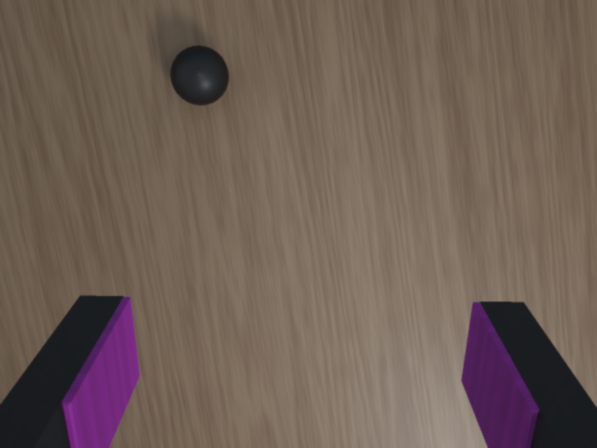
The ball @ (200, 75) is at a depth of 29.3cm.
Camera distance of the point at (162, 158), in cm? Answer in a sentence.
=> Relative to the camera, the point at (162, 158) sits at a depth of 32.8cm.
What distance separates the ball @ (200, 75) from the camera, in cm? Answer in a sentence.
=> Relative to the camera, the ball @ (200, 75) sits at a depth of 29.3cm.
